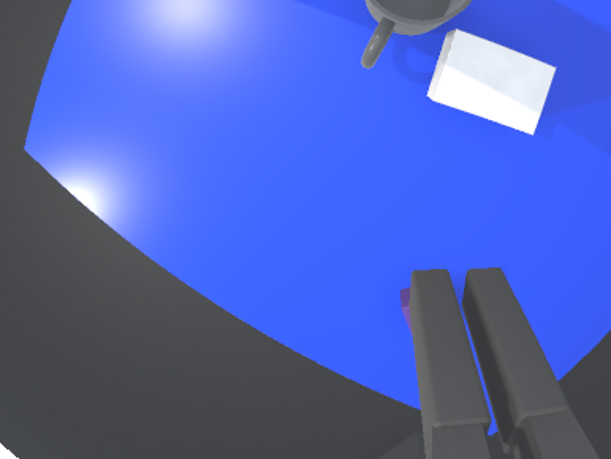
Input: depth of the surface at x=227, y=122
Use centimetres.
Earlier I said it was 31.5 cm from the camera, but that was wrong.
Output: ~35.8 cm.
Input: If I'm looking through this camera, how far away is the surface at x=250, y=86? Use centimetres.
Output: ~34 cm.
